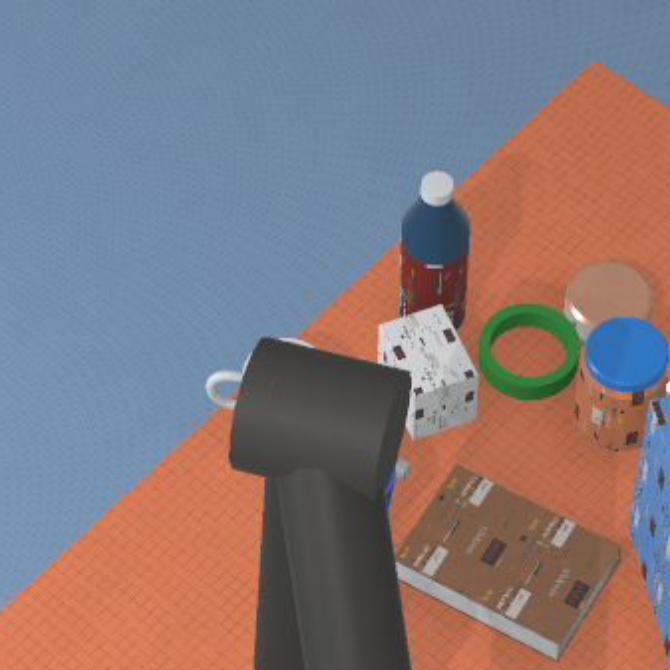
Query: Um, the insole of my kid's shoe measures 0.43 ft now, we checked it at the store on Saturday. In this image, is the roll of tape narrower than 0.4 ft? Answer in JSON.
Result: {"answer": true}
